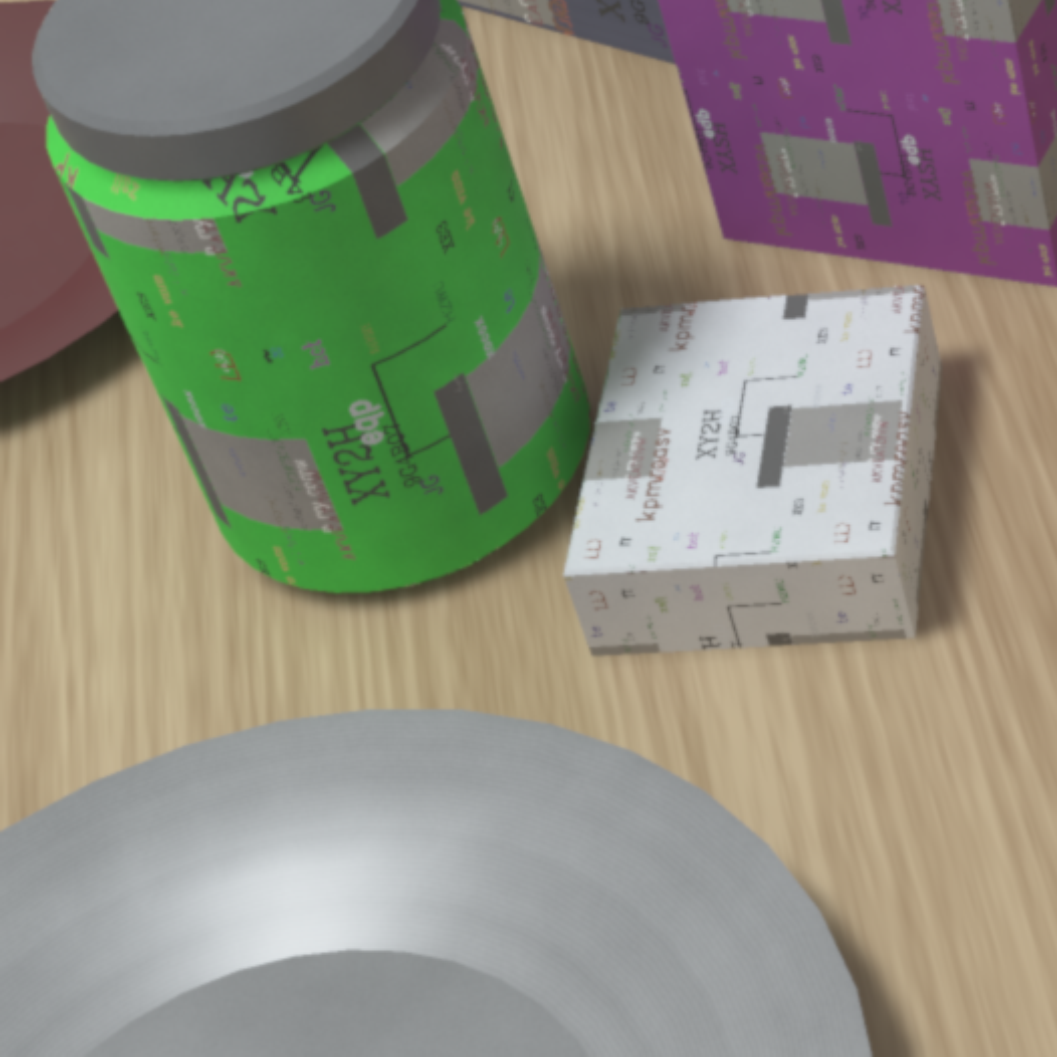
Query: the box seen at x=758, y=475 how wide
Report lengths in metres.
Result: 0.074
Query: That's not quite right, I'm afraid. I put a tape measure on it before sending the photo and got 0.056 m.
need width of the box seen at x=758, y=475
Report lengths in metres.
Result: 0.056
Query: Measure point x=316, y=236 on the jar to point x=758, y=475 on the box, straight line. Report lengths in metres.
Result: 0.08
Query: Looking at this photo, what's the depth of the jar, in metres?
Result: 0.459
